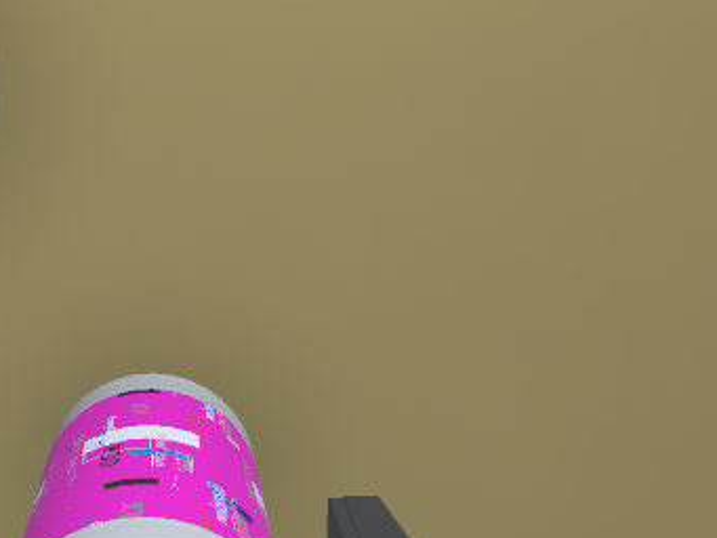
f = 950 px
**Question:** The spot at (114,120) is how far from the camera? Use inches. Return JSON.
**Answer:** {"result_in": 10.7}

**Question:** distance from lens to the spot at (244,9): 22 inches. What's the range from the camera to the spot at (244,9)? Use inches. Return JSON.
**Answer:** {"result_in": 22}

